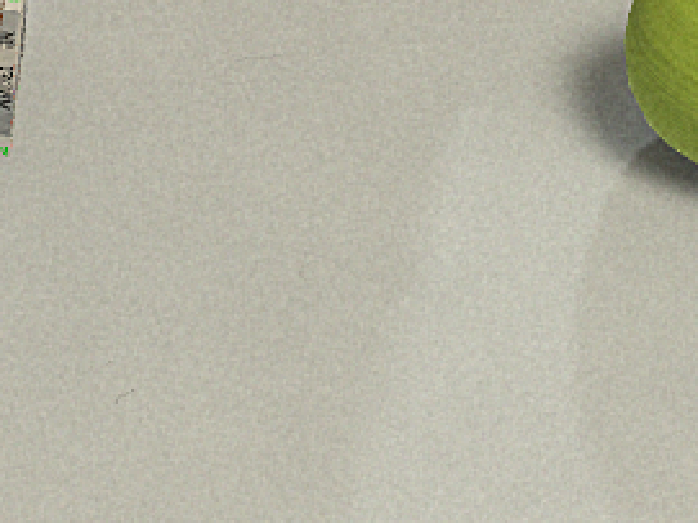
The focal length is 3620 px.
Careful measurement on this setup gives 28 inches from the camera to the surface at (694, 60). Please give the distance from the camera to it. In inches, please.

28

